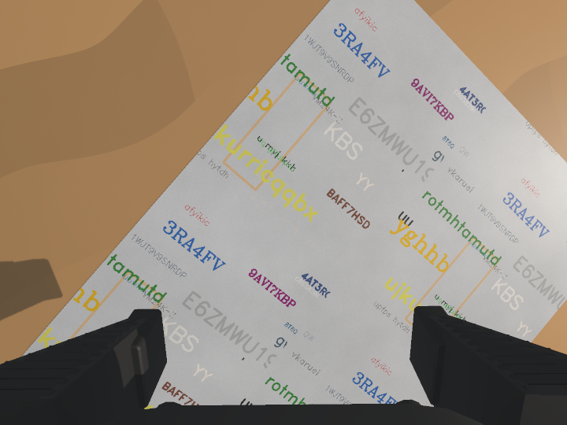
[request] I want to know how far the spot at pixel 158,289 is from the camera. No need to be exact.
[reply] 19 centimetres.
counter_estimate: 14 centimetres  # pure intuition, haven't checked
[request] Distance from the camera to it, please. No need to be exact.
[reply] 19 centimetres.
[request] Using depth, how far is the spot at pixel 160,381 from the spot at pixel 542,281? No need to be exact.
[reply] 22 centimetres.
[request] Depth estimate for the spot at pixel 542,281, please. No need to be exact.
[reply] 22 centimetres.
